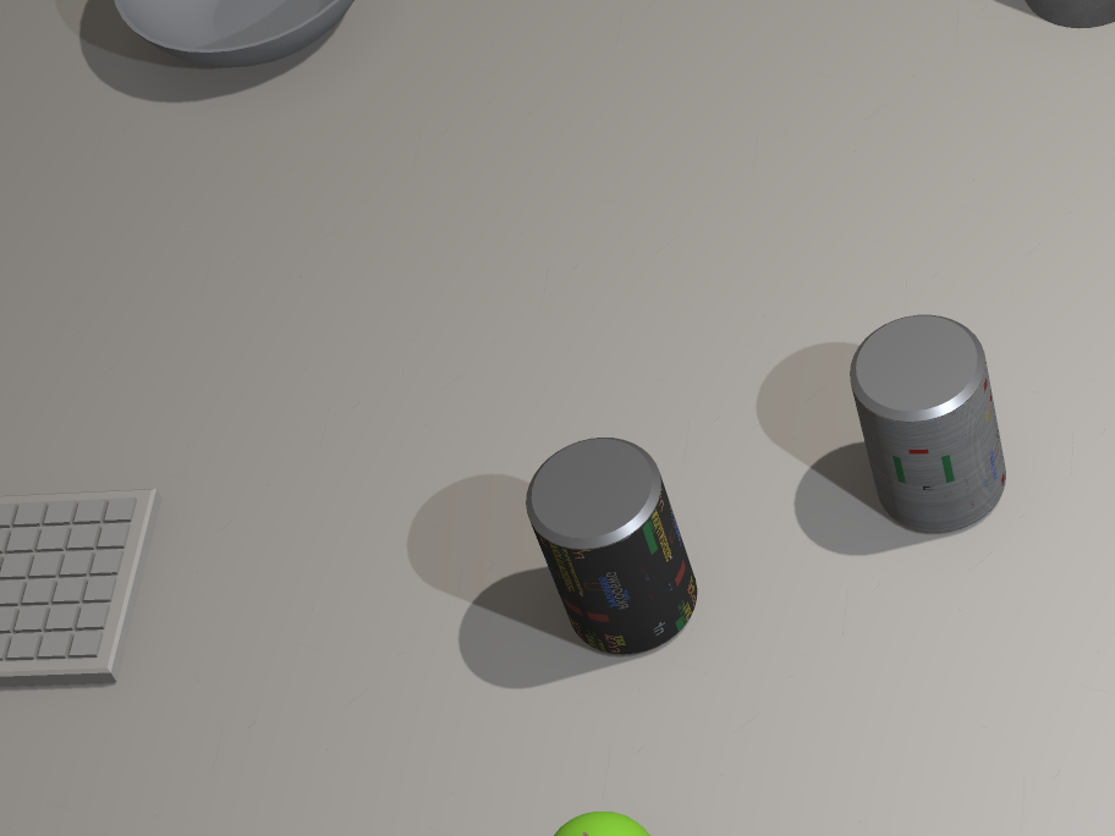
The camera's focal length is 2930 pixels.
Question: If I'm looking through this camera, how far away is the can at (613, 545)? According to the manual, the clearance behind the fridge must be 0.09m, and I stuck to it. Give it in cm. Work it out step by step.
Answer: Physical size ≈ 7.2 cm
Edges: (550, 571), (675, 521)
Apparent size = √((675 − 550)² + (571 − 521)²) = 135 px
Depth = focal length × physical size ÷ apparent size = 2930 × 7.2 ÷ 135 = 156.3 cm
